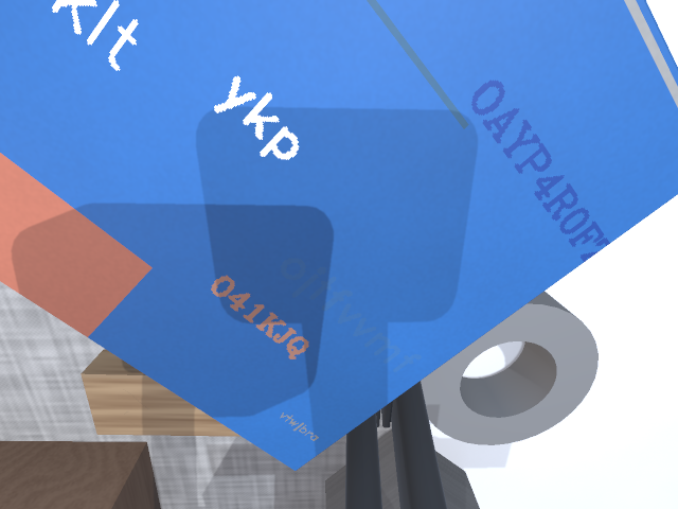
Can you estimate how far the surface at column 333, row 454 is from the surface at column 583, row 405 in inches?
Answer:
Estimated: 4.3 inches.
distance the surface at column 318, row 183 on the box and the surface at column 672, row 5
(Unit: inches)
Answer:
Around 4.6 inches, point to point.
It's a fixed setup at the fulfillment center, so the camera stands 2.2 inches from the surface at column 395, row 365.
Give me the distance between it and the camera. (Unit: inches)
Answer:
I'll go with the given 2.2 inches.
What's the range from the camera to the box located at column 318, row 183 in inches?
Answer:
That's 1.7 inches.
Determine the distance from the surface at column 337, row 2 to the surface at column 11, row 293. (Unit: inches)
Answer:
I get 5 inches.
